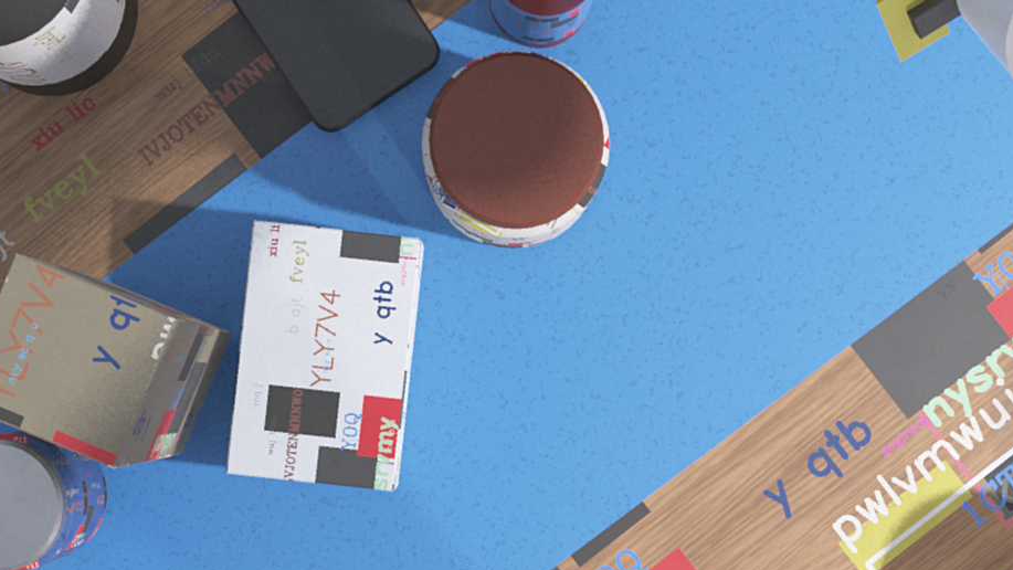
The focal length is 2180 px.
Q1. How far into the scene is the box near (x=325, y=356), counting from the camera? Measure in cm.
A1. 103.1 centimetres

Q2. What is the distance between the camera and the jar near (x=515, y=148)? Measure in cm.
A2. 99.6 centimetres

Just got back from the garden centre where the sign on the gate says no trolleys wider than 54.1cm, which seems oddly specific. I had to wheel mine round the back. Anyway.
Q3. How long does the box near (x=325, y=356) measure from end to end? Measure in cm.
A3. 12 centimetres

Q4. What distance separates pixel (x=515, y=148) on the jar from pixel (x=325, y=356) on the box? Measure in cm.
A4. 13.4 centimetres

